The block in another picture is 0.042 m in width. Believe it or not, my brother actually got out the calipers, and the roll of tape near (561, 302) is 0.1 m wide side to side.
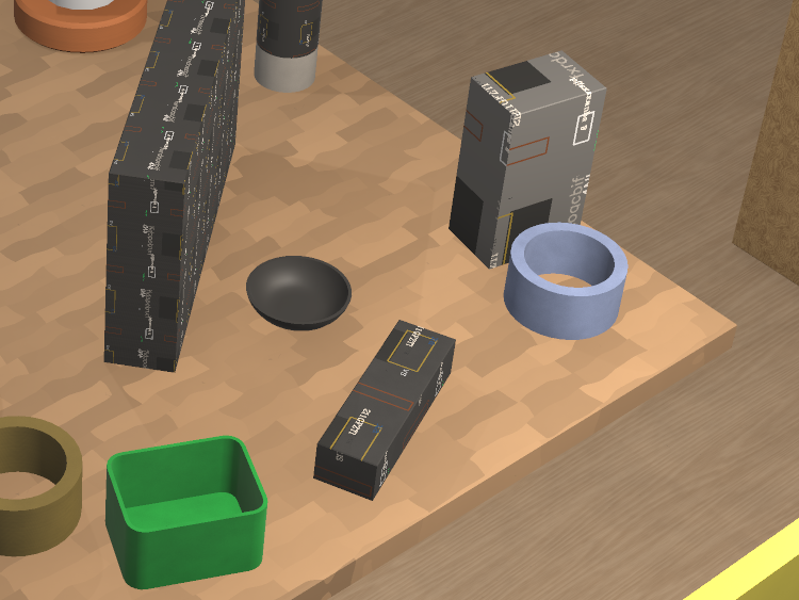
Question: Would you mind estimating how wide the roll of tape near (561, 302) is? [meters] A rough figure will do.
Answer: 0.1 m

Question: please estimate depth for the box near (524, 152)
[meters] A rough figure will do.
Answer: 1.9 m

